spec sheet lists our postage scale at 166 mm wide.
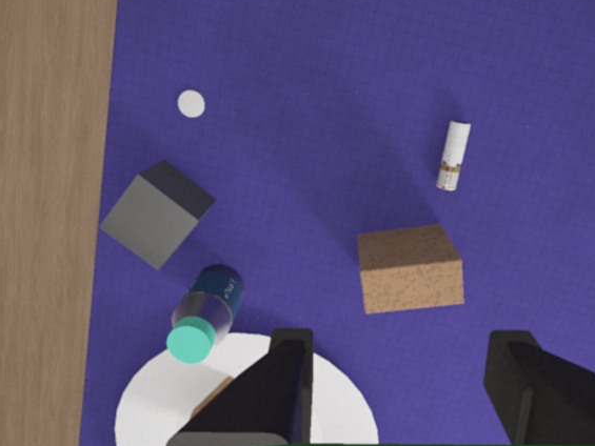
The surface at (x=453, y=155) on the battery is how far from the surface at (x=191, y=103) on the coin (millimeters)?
199 mm
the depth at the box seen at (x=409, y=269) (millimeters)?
318 mm
